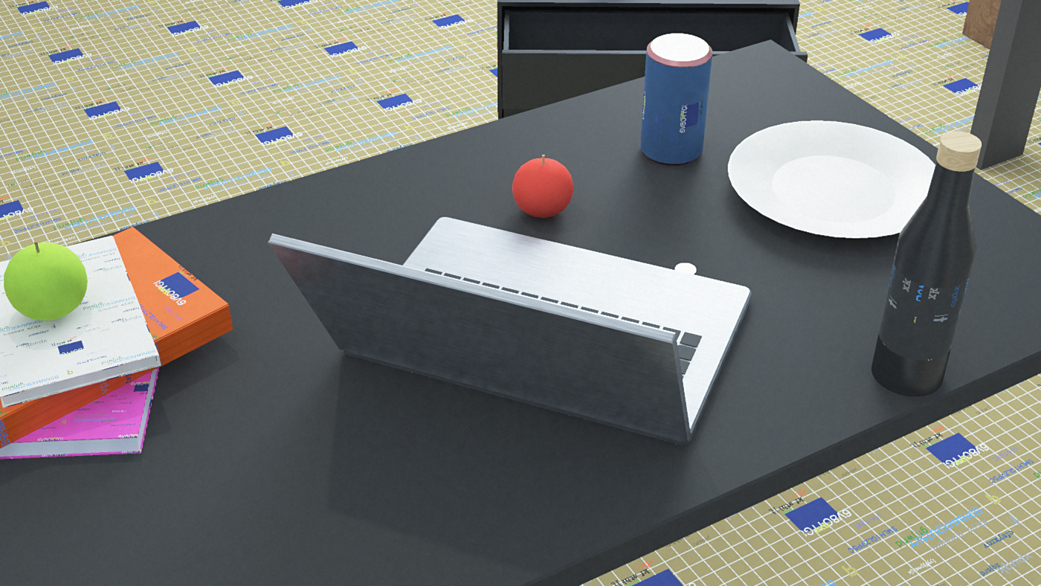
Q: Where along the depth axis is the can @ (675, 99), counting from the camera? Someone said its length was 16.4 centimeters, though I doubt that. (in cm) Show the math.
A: Actual size ≈ 13.3 cm
Edges: (671, 165), (680, 34)
Apparent size = √((680 - 671)² + (165 - 34)²) = 131 px
Focal length ≈ 1390 px
Distance from the camera = focal length · actual size / apparent size = 1390 · 13.3 / 131 = 141.1 cm
